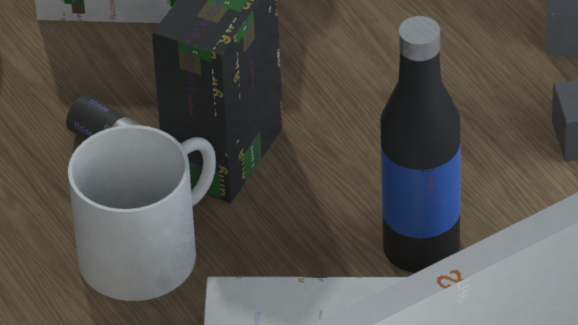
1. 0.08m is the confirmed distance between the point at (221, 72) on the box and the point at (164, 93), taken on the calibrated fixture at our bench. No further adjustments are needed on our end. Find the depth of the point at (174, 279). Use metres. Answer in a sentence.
The camera is 3.2m from the point at (174, 279).
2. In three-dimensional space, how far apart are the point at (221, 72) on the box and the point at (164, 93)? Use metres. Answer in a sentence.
It comes to 0.08m.
